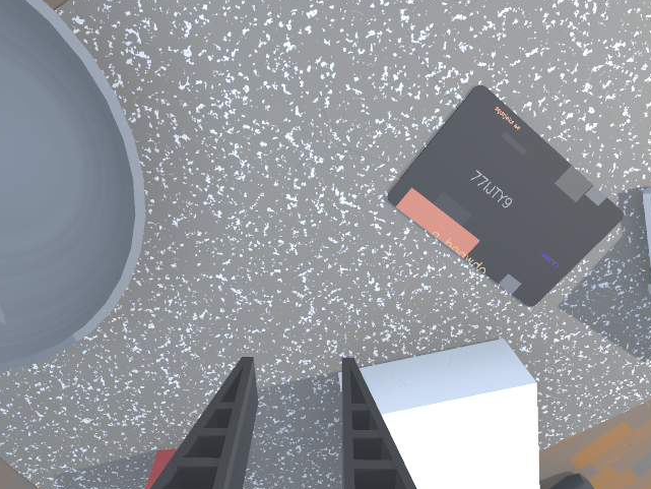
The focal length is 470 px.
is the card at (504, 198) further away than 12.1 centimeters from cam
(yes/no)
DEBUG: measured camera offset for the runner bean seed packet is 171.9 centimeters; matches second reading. yes
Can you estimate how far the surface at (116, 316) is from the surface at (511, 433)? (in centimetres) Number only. 17.1
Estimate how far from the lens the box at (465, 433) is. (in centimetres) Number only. 19.2
